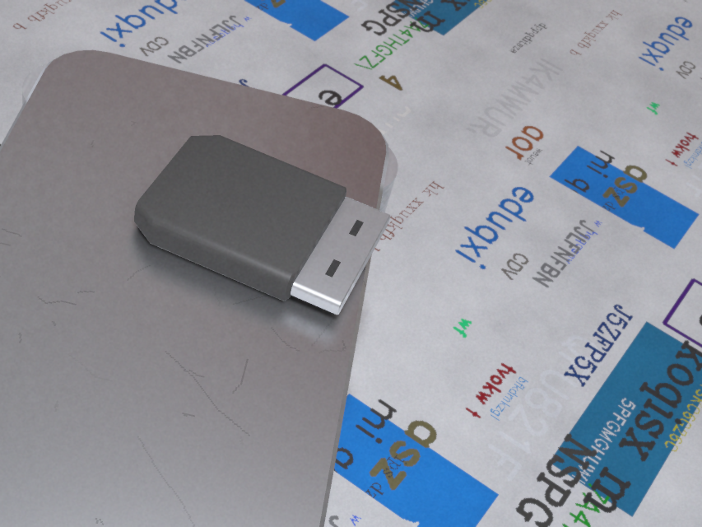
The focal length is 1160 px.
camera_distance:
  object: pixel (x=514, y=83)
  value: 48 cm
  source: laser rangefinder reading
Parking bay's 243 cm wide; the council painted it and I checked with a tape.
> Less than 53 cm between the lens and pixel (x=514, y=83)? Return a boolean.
true
